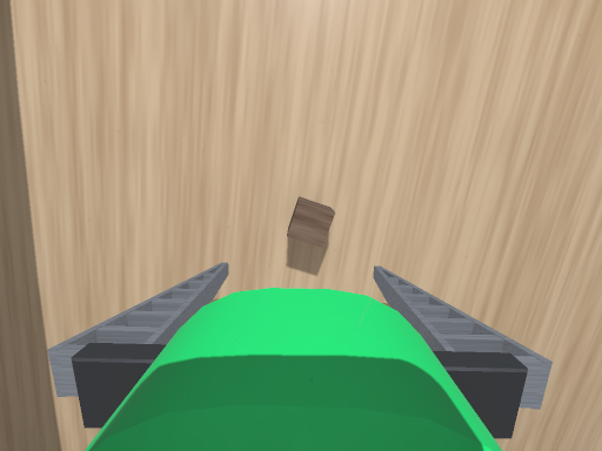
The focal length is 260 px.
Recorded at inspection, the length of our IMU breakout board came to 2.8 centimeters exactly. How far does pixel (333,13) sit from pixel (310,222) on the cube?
around 11.3 centimeters
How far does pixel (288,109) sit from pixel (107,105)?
around 10.3 centimeters
